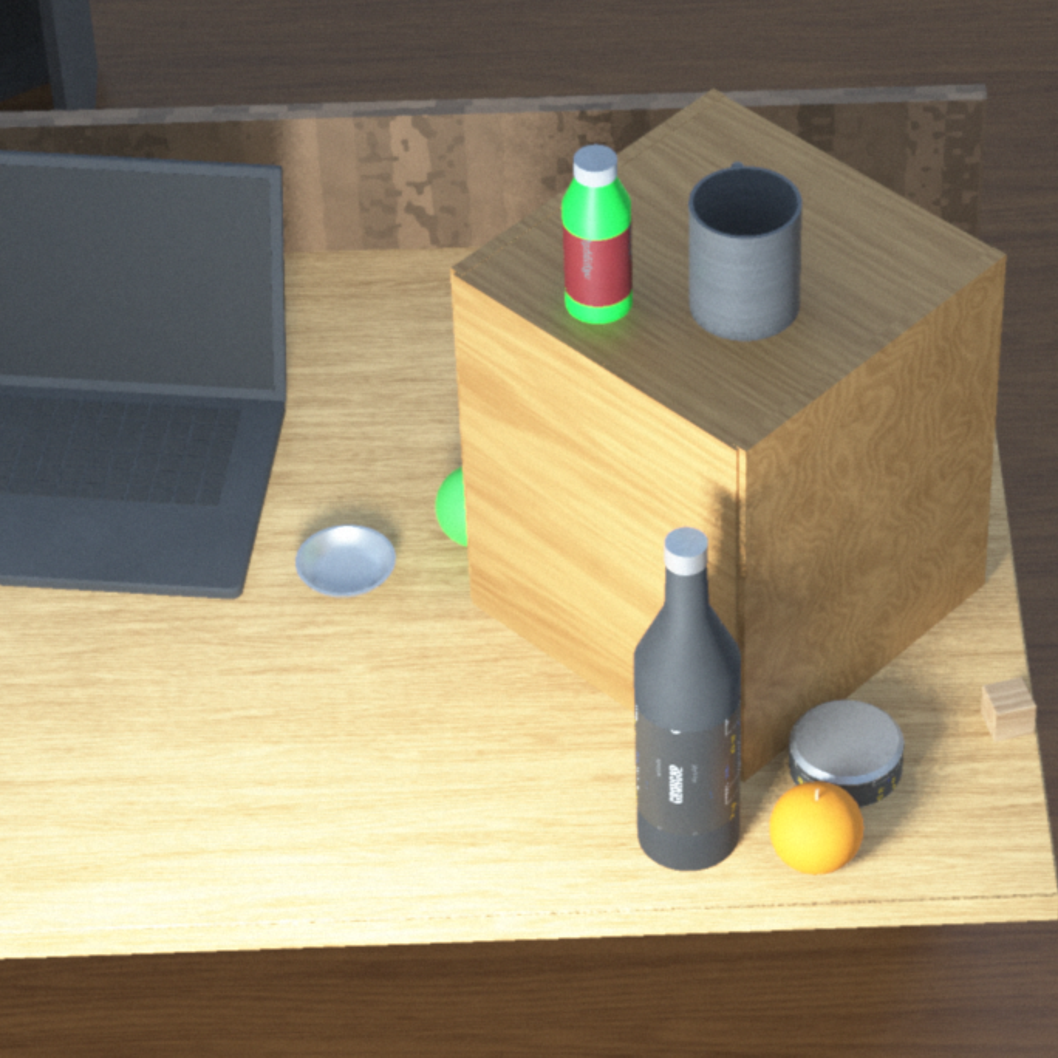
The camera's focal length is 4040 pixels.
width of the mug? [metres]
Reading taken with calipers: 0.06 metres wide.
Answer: 0.06 metres
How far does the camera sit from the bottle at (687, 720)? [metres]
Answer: 2.18 metres
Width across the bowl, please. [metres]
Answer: 0.06 metres
